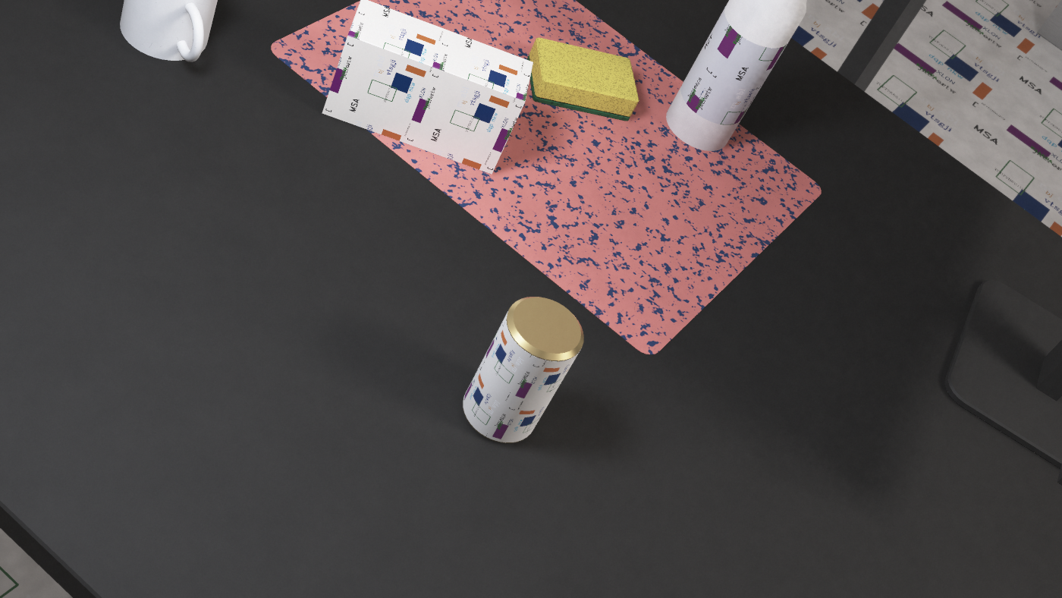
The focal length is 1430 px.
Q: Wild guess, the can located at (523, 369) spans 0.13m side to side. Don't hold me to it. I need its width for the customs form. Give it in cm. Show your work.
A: Distance ~ 115.5 cm
Edges: (487, 351), (557, 388)
Size in pixels = sqrt((557 - 487)**2 + (388 - 351)**2) = 79 px
True size = distance * size in pixels / focal length = 115.5 * 79 / 1430 = 6.4 cm
